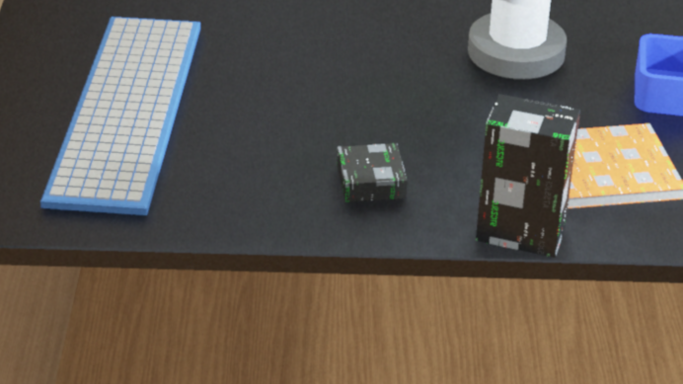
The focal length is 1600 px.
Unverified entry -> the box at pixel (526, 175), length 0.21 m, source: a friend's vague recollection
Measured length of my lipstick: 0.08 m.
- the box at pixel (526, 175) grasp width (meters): 0.1
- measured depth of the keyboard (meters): 2.08
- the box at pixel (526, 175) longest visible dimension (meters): 0.18
